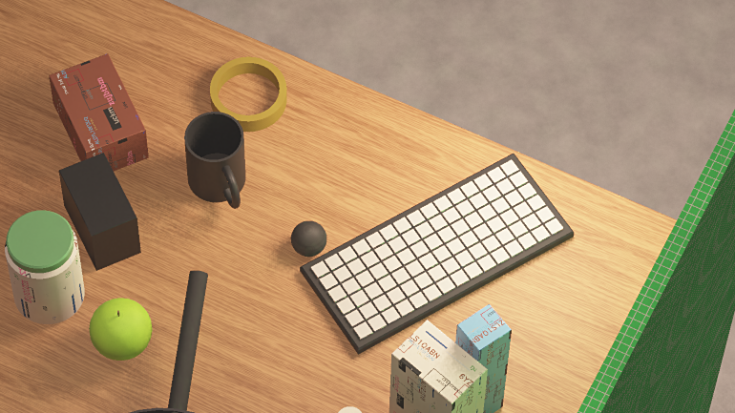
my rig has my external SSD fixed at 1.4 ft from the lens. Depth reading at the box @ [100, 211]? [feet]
10.9
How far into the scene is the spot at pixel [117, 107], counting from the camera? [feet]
11.2
